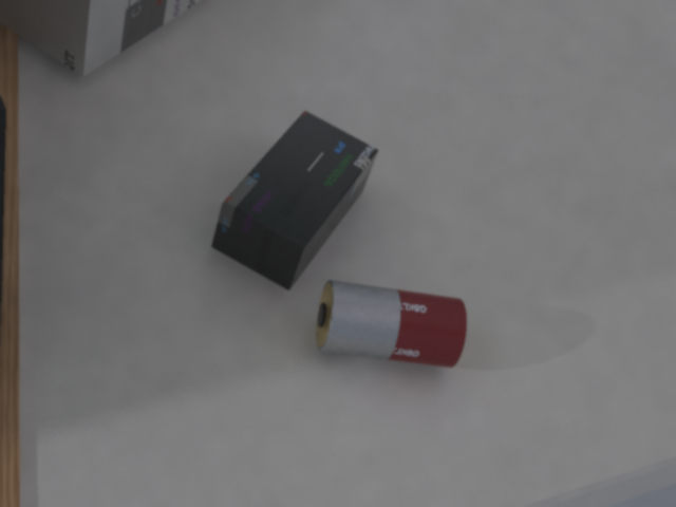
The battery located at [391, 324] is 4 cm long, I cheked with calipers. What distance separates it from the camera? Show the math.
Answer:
Physical span ≈ 4.0 cm (as stated)
Edges: (318, 314), (465, 335)
Span in pixels = √((465 - 318)² + (335 - 314)²) = 148 px
Focal length ≈ 1040 px
Distance from the camera = focal length × physical span / span in pixels = 1040 × 4.0 / 148 = 28.1 cm
